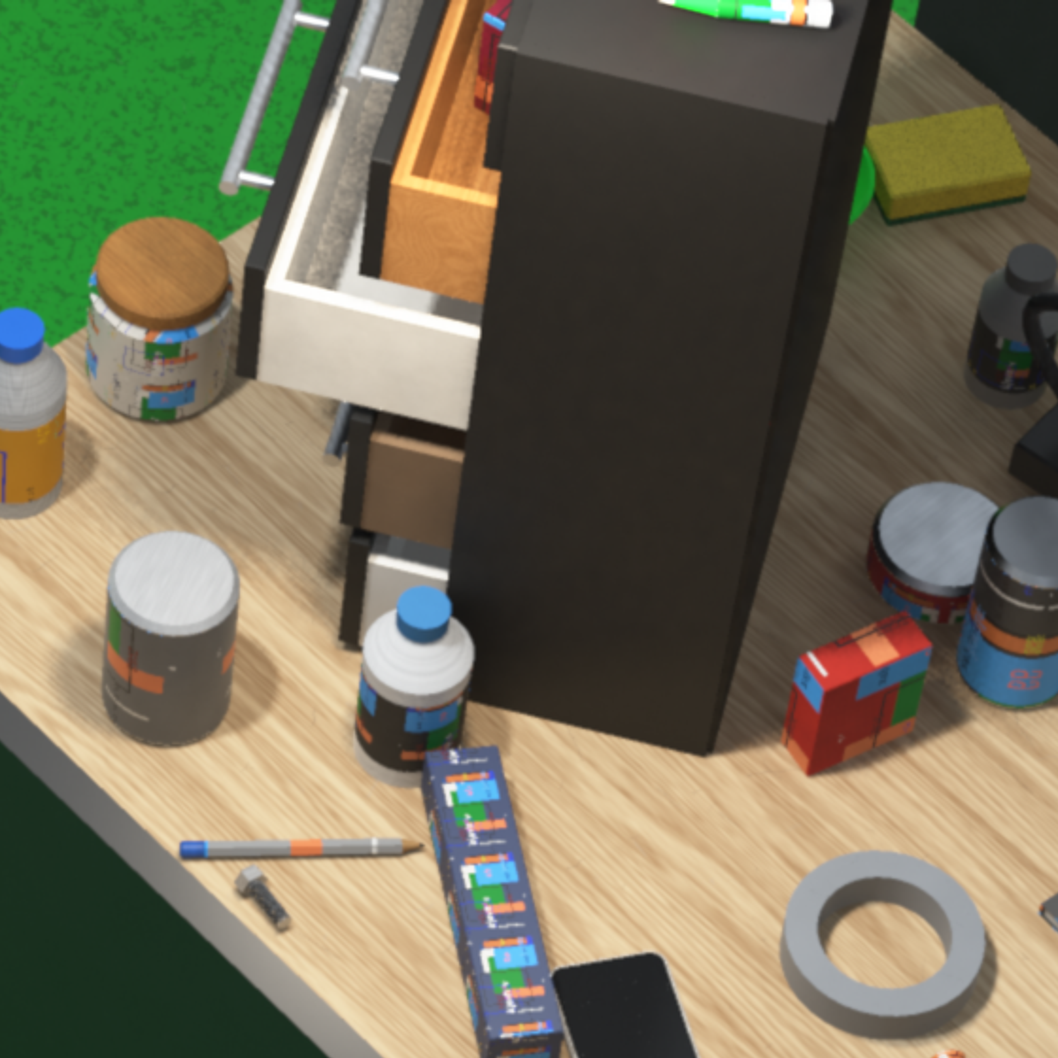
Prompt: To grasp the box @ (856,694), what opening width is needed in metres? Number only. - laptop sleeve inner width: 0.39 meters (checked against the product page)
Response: 0.09

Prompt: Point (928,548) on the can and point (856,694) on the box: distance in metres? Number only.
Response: 0.14

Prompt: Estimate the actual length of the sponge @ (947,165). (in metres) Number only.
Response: 0.09

